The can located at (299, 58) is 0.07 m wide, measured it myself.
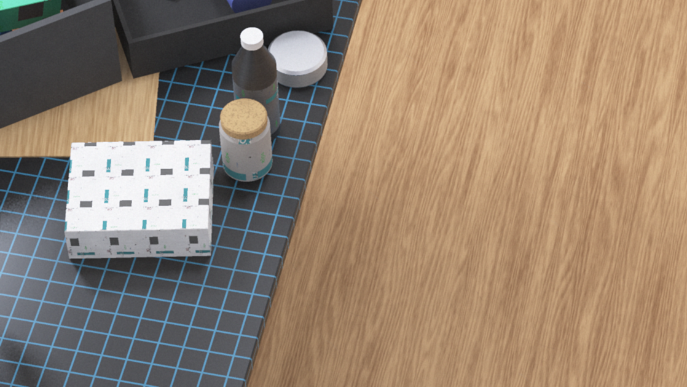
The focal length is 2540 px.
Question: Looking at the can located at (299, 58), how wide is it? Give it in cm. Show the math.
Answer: Physical span ≈ 7.0 cm (as stated)
There's nothing to calculate: the width is 7.0 cm.
